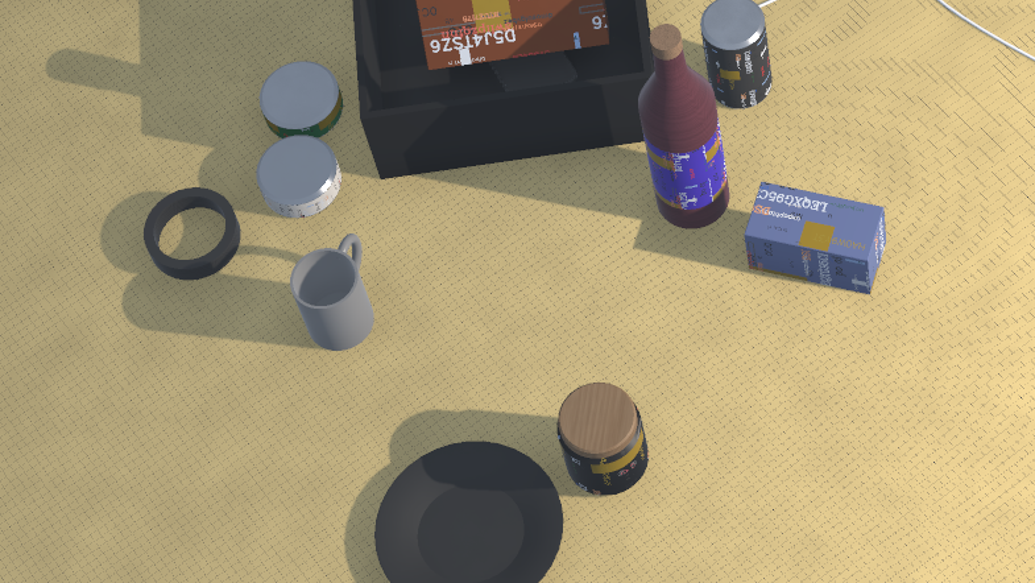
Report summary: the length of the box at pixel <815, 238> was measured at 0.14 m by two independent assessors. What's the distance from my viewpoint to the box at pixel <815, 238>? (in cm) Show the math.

Real size ≈ 14.0 cm, as given
Opposite edges: (748, 223), (882, 252)
Apparent size = √((882 - 748)² + (252 - 223)²) = 137 px
Focal length ≈ 3060 px
Distance from the camera = focal length × real size / apparent size = 3060 × 14.0 / 137 = 312.7 cm
